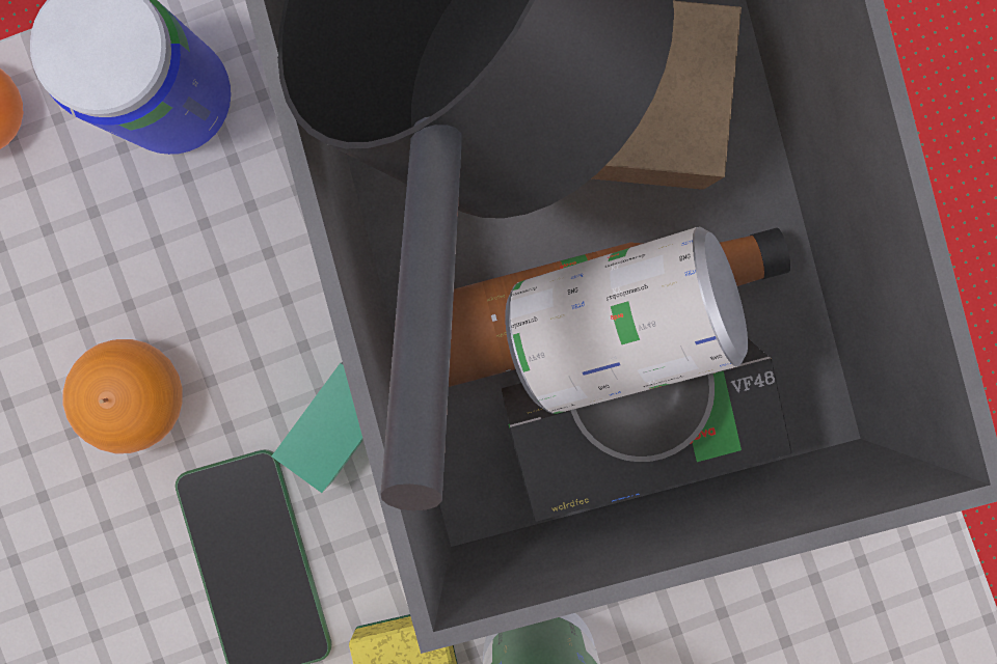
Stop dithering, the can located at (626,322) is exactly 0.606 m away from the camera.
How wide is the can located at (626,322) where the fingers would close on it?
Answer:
~0.072 m
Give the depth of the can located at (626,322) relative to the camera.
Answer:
0.606 m
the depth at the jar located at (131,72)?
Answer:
~0.662 m
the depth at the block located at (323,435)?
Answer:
~0.777 m
